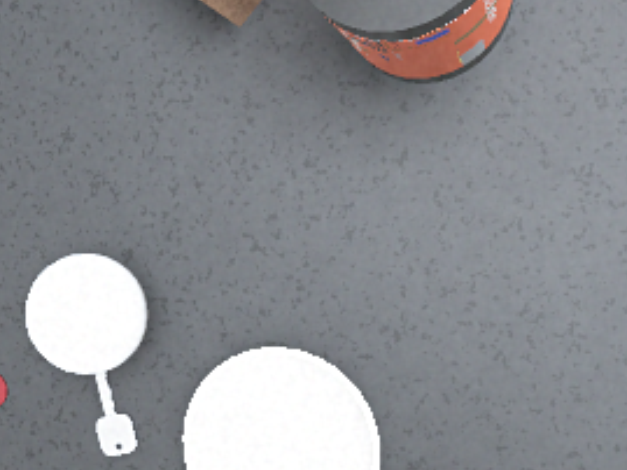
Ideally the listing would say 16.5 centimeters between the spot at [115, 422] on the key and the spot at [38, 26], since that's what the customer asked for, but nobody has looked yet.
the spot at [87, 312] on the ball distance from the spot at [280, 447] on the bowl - 11.1 centimeters
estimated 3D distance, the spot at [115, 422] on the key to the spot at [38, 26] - 20.1 centimeters
